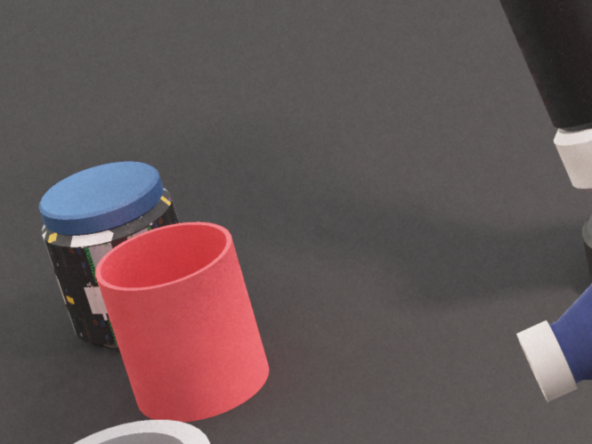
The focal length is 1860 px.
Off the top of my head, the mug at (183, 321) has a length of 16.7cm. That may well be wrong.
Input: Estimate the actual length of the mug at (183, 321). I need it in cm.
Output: Roughly 12.5cm at its longest.
